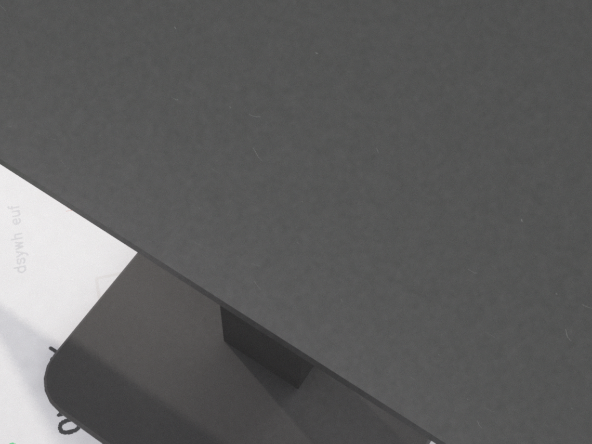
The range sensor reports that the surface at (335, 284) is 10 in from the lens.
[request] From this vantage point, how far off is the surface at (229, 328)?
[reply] 15.3 in
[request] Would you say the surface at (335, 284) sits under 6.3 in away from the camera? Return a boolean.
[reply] false
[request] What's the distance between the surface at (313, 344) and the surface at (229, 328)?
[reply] 3.4 in
